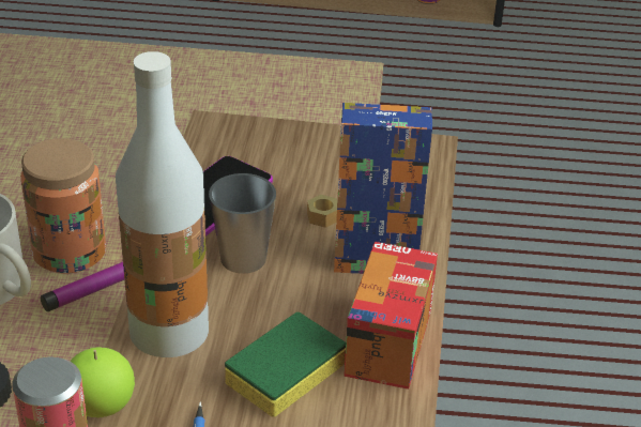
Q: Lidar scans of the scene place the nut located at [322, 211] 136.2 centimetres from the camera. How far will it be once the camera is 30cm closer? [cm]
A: That comes to 106.2cm.
